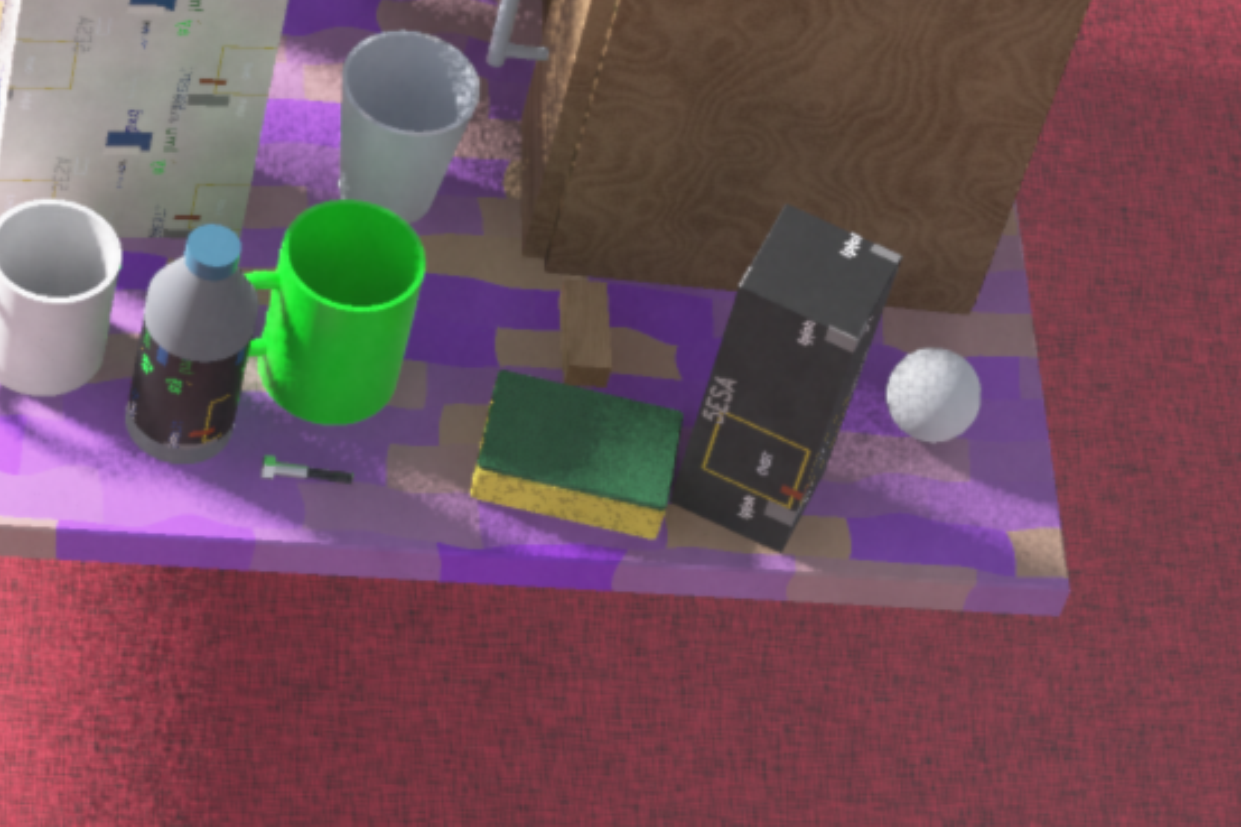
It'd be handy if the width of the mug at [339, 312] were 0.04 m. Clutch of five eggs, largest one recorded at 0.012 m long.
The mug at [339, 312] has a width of 0.08 m.
